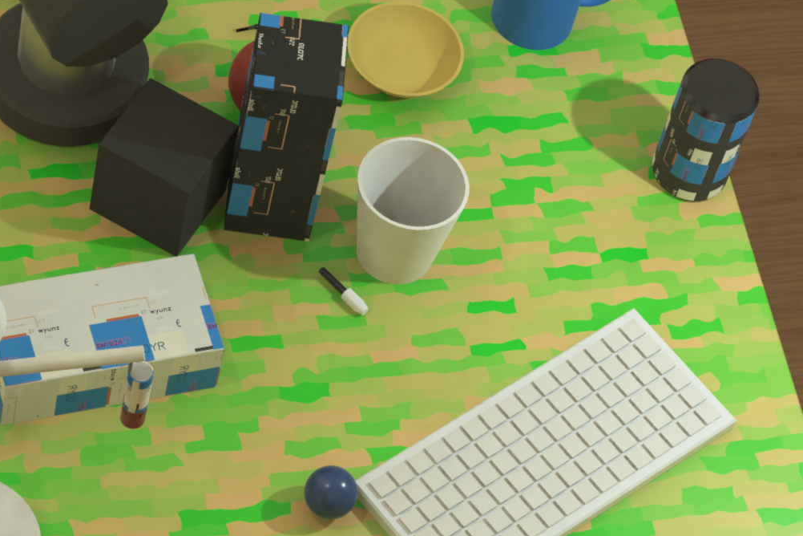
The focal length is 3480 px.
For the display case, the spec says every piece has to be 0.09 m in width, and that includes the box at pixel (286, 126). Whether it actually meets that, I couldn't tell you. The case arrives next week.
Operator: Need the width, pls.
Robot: 0.08 m
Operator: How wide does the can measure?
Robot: 0.06 m
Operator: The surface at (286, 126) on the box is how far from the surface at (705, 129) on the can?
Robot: 0.37 m
